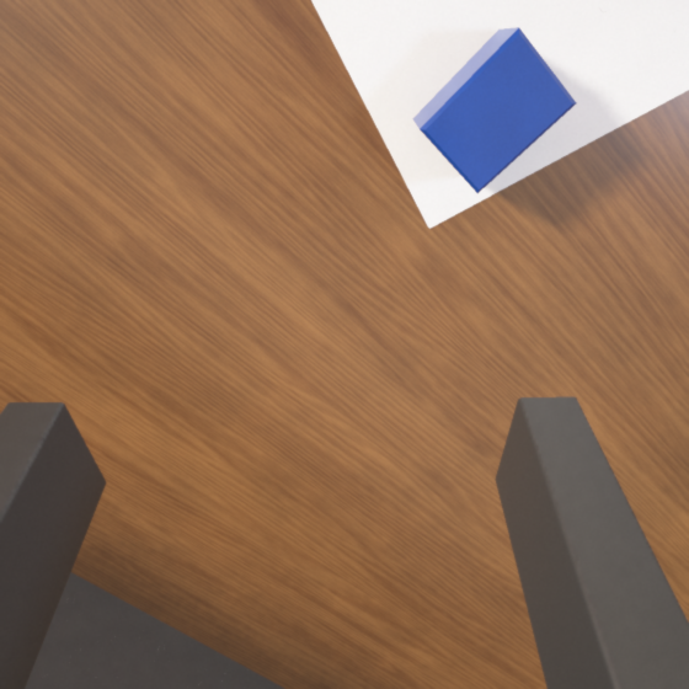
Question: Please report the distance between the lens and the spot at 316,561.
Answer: 35.8 cm

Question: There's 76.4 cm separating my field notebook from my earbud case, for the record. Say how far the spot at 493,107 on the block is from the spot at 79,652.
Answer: 39 cm

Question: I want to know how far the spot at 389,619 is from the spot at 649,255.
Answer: 29.8 cm

